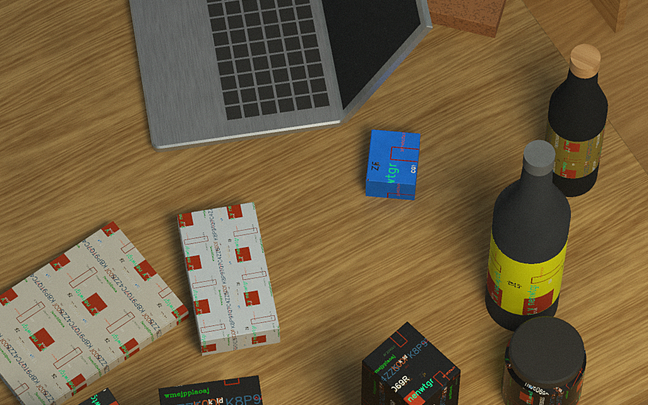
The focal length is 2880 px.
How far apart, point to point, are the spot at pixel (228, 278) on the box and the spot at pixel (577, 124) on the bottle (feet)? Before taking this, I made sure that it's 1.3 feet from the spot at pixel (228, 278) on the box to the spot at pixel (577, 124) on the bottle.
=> The answer is 1.3 feet.
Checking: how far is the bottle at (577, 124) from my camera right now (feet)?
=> The camera is 9.7 feet from the bottle at (577, 124).
